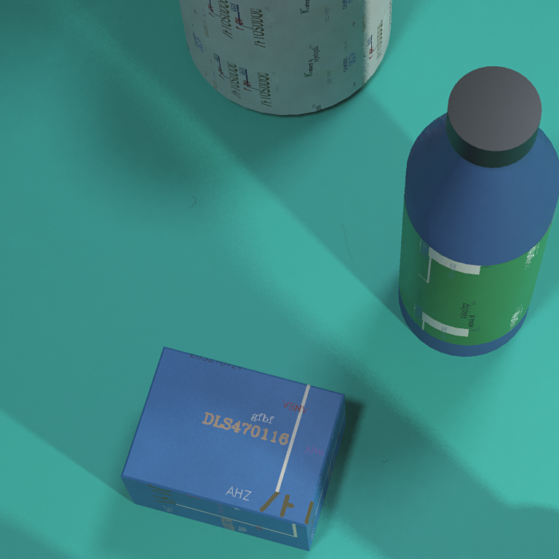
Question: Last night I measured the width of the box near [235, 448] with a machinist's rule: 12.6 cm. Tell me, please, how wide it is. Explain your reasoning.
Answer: Physical span = 12.6 cm, as given
There's nothing to calculate: the width is 12.6 cm.
